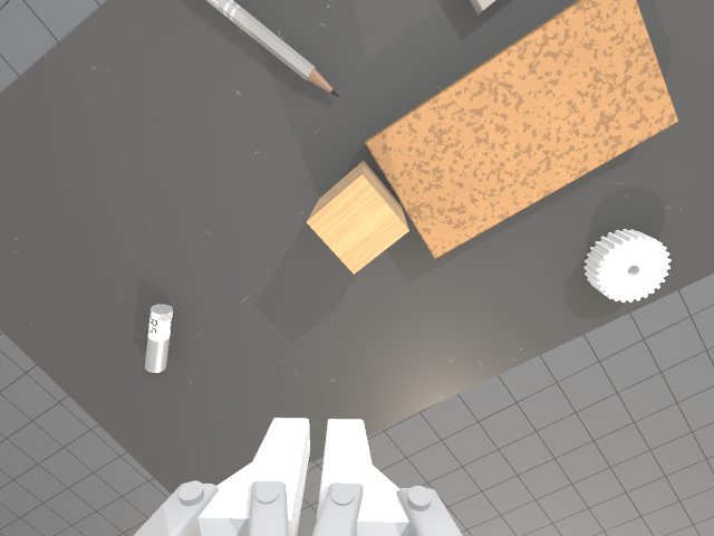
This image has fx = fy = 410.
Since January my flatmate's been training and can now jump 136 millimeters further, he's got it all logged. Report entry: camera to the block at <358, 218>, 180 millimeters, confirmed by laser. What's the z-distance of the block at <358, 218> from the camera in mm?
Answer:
180
